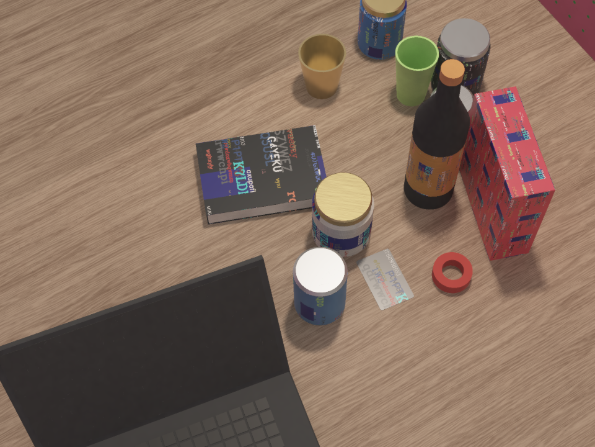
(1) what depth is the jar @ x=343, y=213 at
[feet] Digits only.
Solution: 4.6
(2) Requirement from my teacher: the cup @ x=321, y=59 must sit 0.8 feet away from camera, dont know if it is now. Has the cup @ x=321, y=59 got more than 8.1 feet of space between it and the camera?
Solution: no
